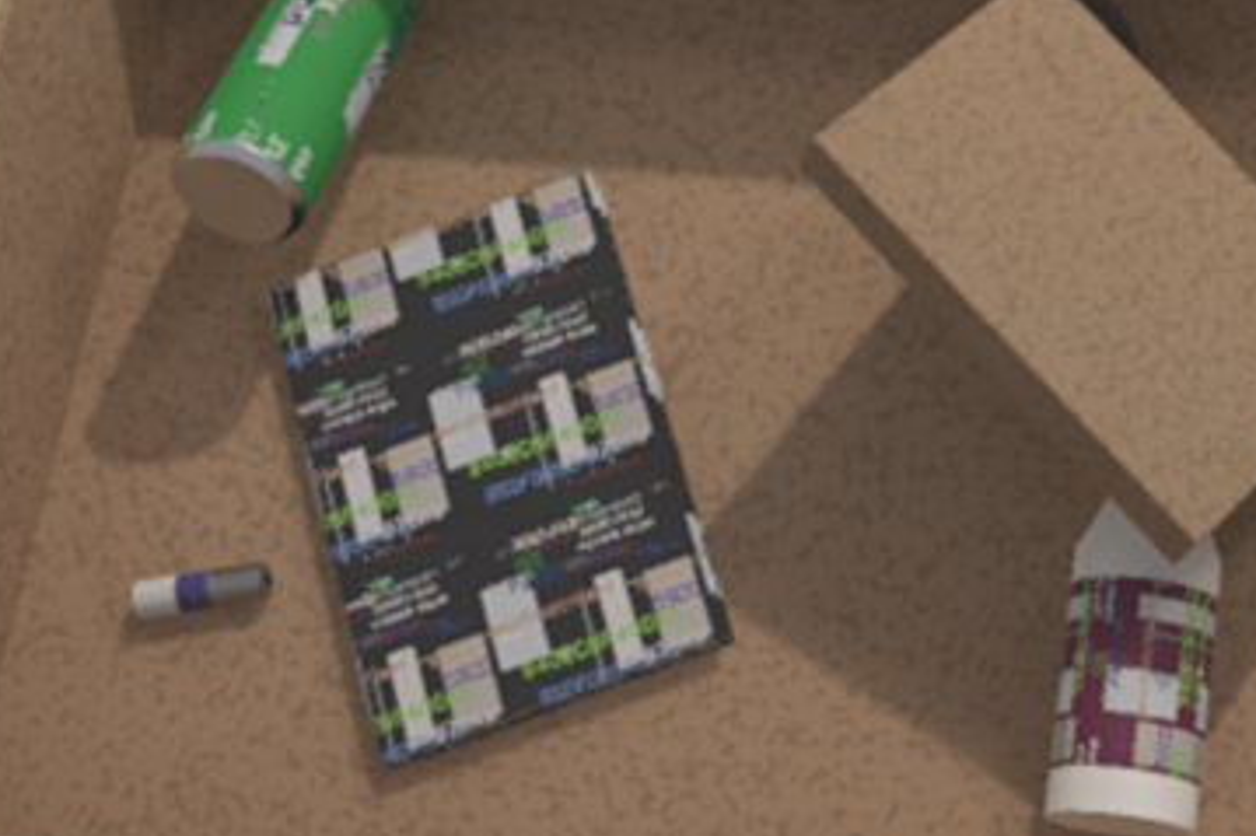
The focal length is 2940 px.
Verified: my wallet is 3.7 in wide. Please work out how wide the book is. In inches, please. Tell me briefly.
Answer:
The width across the book works out to 5.3 in.
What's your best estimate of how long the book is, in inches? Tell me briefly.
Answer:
The span of the book along its longest direction is 7.8 in.
